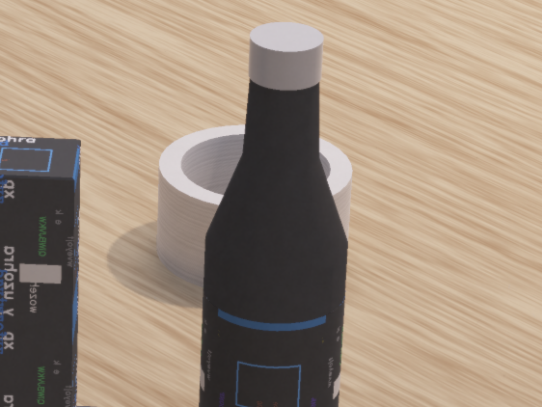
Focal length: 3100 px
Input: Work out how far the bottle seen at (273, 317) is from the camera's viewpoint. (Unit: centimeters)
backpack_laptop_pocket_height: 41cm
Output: 128
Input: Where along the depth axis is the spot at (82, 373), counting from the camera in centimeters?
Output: 147
